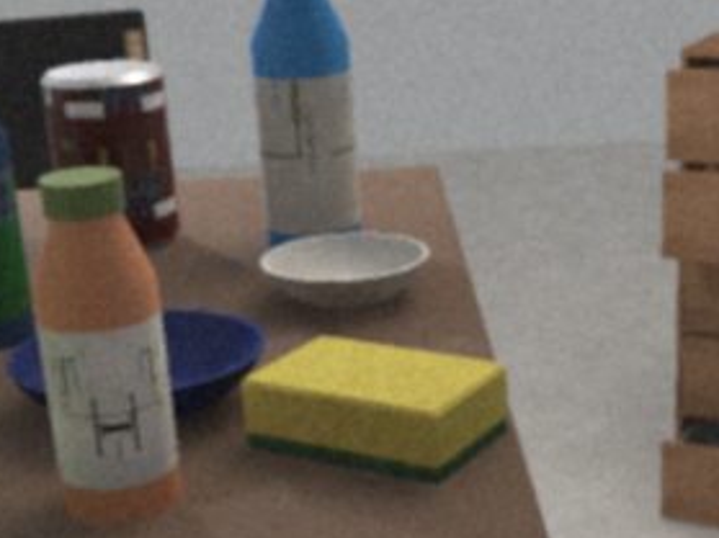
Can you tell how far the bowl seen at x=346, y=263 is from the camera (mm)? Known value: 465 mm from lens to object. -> 465
